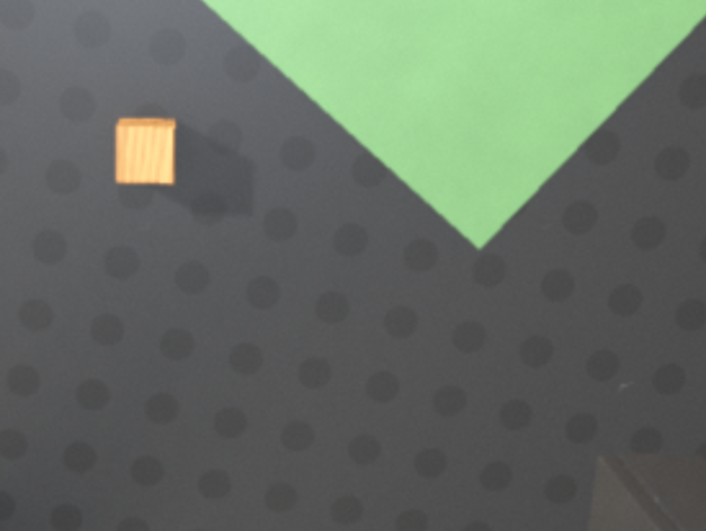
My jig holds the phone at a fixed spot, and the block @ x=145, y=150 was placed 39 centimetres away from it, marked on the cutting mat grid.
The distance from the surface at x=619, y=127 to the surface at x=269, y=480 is 20.7 centimetres.
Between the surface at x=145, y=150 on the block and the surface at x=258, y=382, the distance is 11.5 centimetres.
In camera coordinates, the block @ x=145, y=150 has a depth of 39 centimetres.
